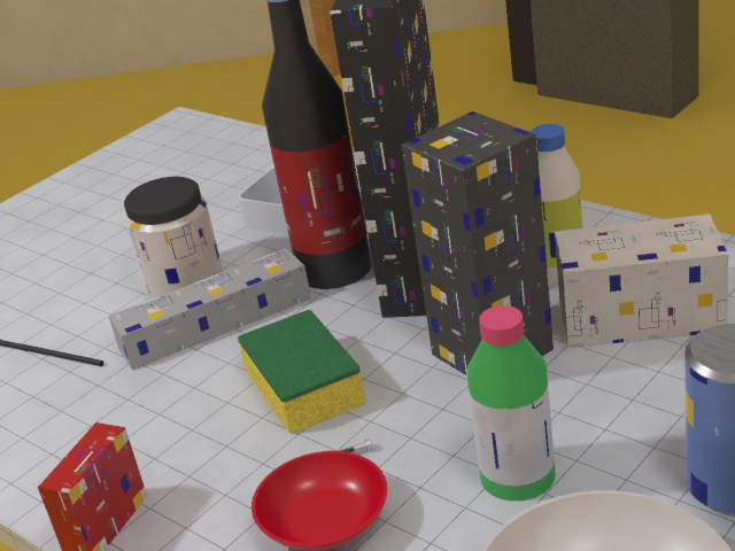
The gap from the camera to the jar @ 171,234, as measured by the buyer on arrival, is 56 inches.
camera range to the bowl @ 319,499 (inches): 44.5
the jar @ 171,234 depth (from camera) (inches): 56
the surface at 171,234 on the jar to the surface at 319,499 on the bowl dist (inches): 17.1
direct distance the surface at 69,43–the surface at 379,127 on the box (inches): 162.9
